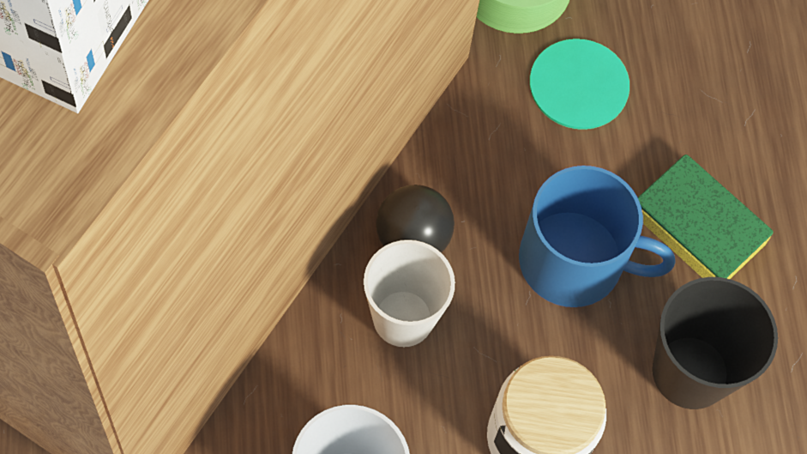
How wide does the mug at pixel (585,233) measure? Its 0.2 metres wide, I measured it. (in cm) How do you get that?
Actual span ≈ 20.0 cm (your figure)
Answer: 20.0 cm
